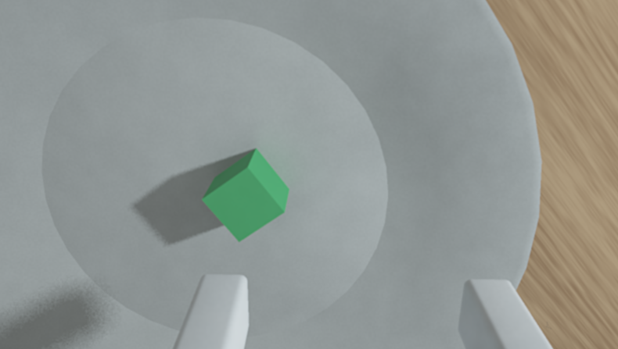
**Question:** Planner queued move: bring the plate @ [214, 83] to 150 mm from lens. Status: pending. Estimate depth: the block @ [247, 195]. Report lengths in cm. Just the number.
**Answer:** 18.3

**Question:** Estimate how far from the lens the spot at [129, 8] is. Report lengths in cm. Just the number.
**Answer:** 17.9

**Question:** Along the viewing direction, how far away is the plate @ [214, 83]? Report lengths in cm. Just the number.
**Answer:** 19

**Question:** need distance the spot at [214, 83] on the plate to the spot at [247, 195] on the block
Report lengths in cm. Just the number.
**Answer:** 4.4

